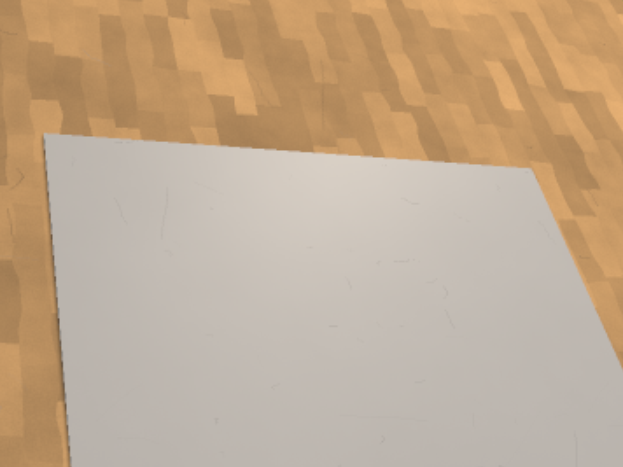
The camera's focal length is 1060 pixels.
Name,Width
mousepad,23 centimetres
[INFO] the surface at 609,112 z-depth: 63.9 centimetres
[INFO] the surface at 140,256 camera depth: 45.4 centimetres
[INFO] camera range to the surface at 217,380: 42.3 centimetres
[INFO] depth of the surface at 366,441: 42.4 centimetres
